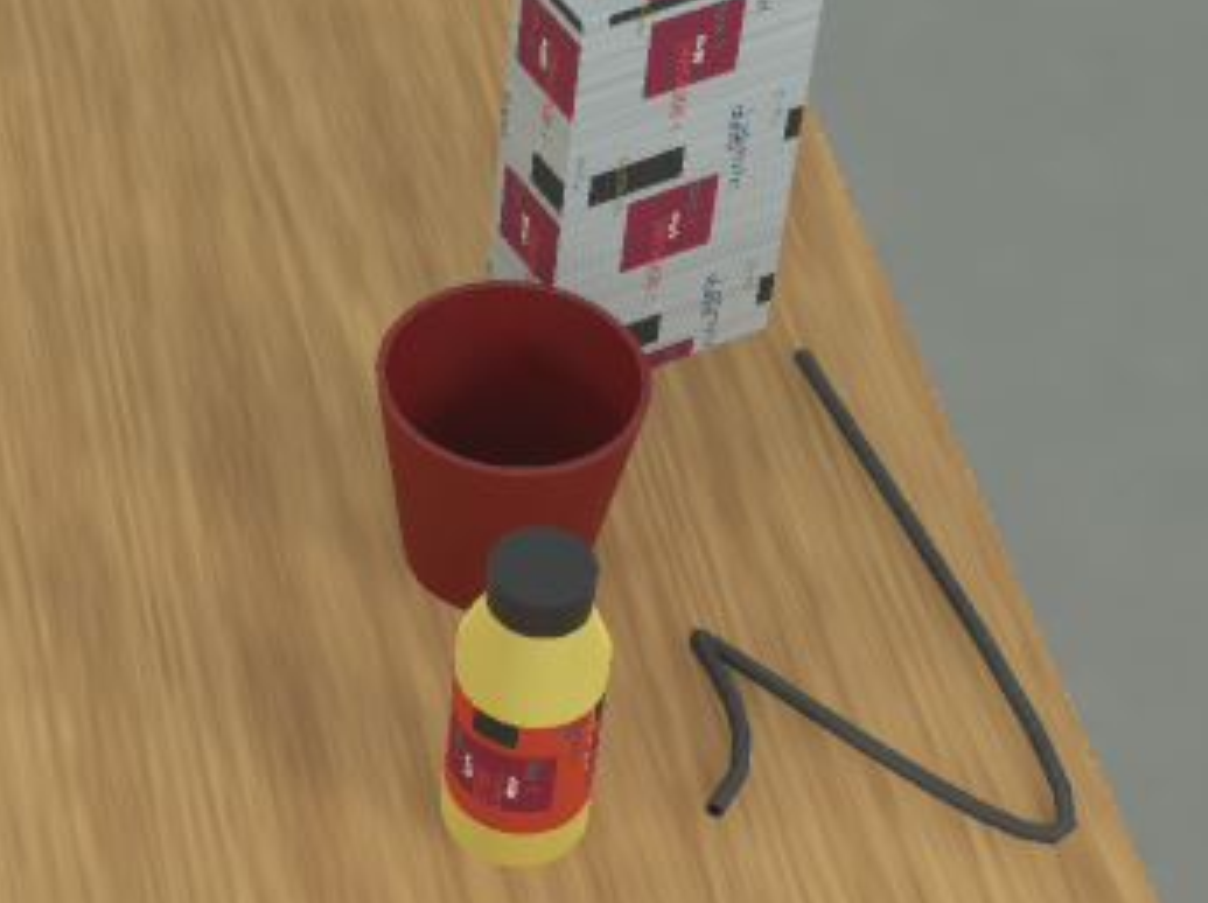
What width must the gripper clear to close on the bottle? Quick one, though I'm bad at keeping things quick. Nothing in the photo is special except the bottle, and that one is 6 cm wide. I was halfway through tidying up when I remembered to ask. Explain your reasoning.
Real span ≈ 6.0 cm (from the question)
There's nothing to calculate: the width is 6.0 cm.
